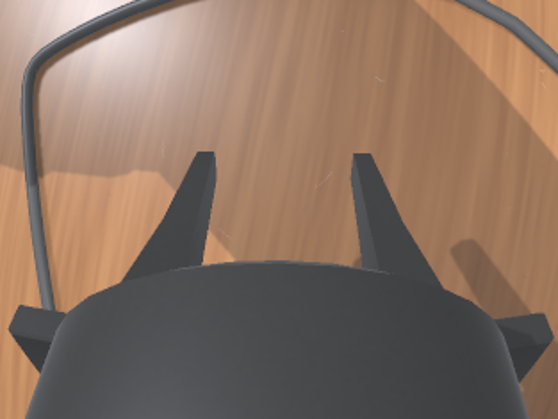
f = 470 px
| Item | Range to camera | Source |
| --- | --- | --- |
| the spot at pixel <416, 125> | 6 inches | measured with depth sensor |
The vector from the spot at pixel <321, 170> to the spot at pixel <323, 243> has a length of 1 inch.
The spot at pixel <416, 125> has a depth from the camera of 6 inches.
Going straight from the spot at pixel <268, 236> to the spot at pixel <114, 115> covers 3 inches.
